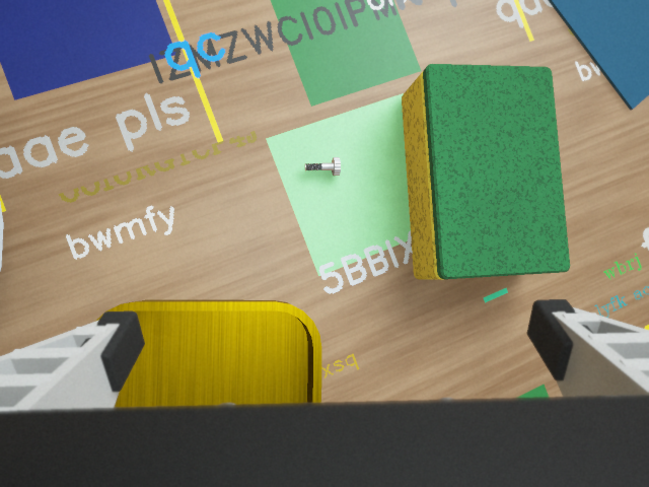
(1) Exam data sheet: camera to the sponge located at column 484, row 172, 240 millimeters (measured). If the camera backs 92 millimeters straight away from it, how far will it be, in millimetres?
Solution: 332
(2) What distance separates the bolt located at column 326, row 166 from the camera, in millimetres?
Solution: 261
